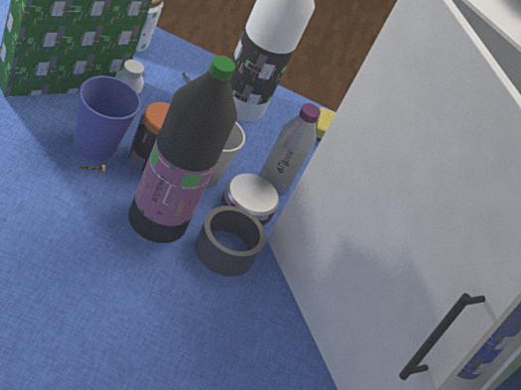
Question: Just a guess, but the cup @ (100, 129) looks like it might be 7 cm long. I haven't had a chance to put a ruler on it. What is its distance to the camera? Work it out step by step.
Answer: Actual span ≈ 12.5 cm
Opposite edges: (81, 155), (119, 79)
Apparent span = √((119 − 81)² + (155 − 79)²) = 85 px
Focal length ≈ 980 px
Distance = focal length × actual span / apparent span = 980 × 12.5 / 85 = 144.1 cm
